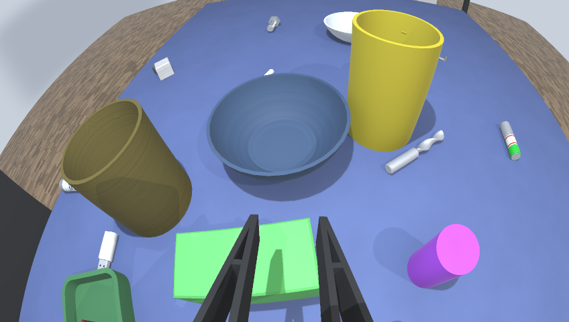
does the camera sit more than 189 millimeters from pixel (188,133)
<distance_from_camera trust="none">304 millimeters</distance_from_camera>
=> yes
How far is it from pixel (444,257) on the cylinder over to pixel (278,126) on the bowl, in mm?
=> 192
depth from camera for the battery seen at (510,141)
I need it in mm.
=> 198
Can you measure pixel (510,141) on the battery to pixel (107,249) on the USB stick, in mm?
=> 439
